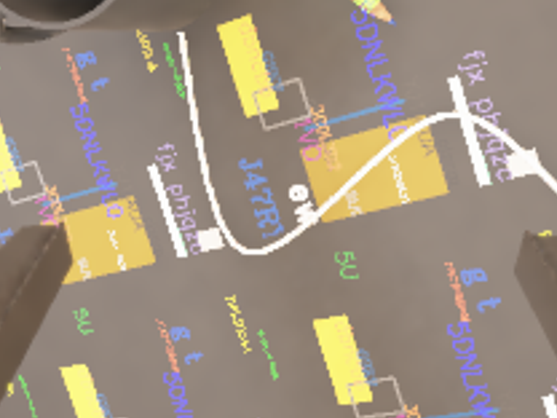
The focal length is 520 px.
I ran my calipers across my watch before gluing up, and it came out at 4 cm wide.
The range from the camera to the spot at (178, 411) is 42 cm.
